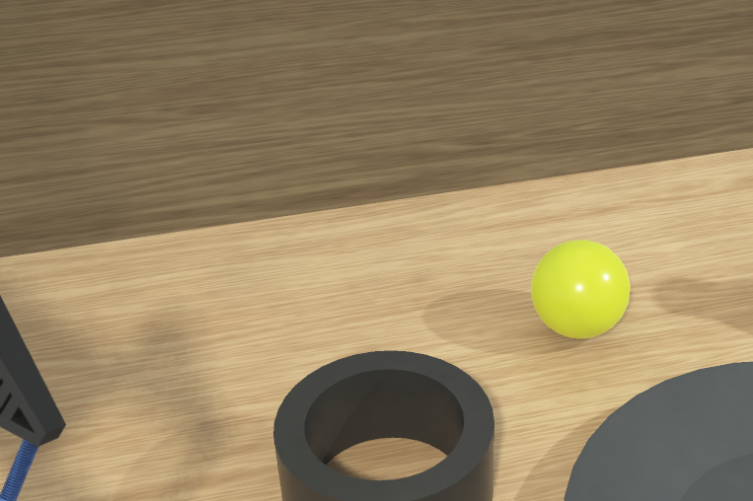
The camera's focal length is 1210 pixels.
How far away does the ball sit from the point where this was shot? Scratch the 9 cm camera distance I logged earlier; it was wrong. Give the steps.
Real span ≈ 5.5 cm
Edges: (545, 254), (615, 324)
Span in pixels = √((615 − 545)² + (324 − 254)²) = 99 px
Depth = focal length × real span ÷ span in pixels = 1210 × 5.5 ÷ 99 = 67.2 cm
